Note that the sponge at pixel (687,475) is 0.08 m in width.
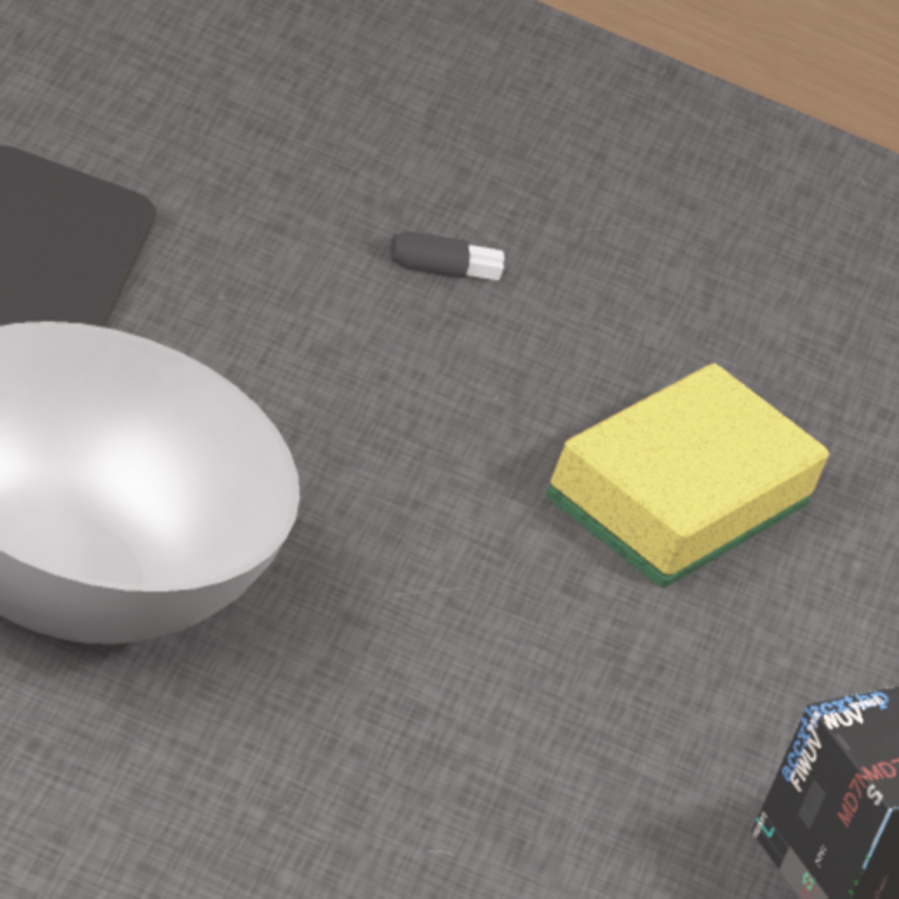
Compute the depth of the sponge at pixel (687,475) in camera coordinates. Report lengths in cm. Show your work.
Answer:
True size ~ 8.0 cm (your figure)
Edge pixels: (643, 400), (730, 549)
Size in pixels = sqrt((730 - 643)**2 + (549 - 400)**2) = 173 px
Focal length ~ 4990 px
Distance = focal length * true size / size in pixels = 4990 * 8.0 / 173 = 230.8 cm
